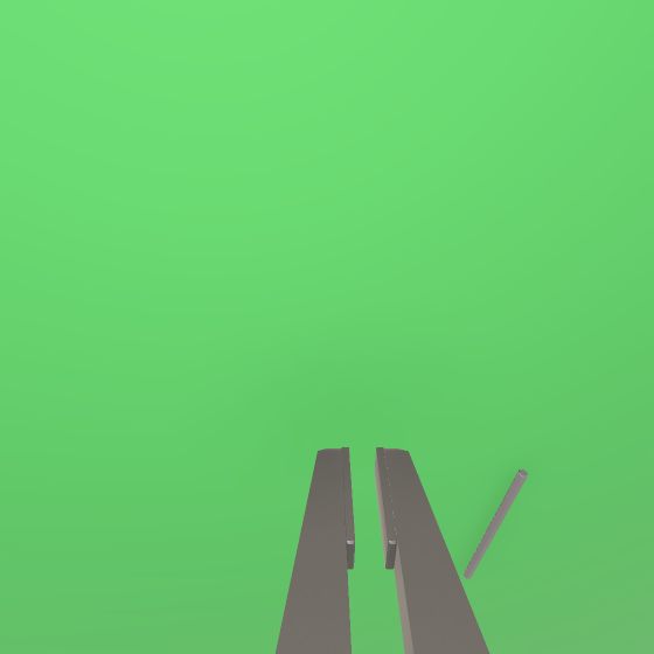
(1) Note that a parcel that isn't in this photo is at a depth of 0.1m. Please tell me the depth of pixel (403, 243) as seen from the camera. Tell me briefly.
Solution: Roughly 0.124m from the viewpoint.
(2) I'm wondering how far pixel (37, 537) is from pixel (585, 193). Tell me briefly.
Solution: ~0.178m
